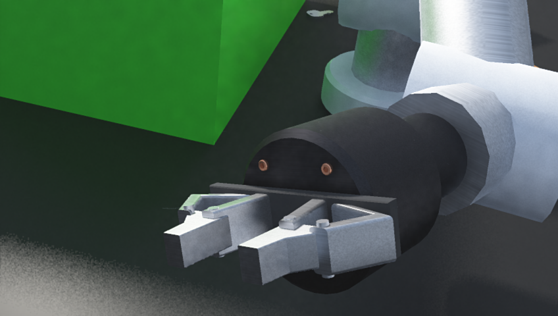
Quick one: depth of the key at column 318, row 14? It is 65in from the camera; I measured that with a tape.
65in

